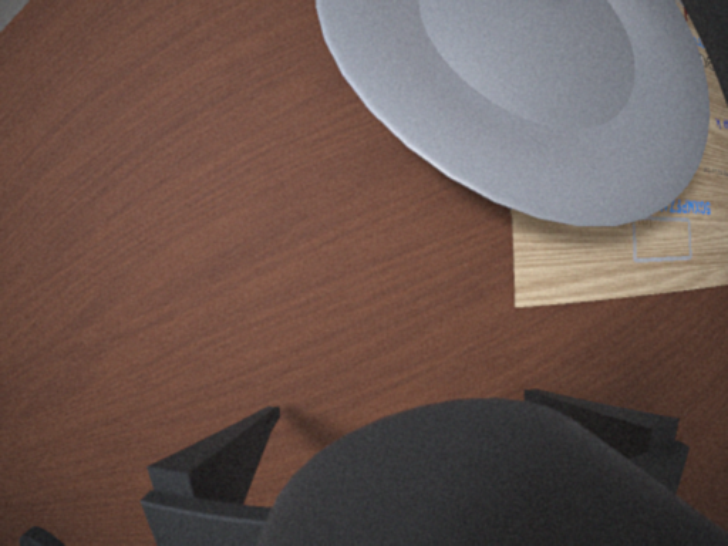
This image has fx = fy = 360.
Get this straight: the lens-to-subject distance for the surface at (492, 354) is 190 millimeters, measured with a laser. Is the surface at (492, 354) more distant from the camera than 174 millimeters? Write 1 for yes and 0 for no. 1
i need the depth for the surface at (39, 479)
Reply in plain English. The surface at (39, 479) is at a depth of 210 millimeters.
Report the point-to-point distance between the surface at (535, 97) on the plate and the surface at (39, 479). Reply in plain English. Going straight from the surface at (535, 97) on the plate to the surface at (39, 479) covers 531 millimeters.
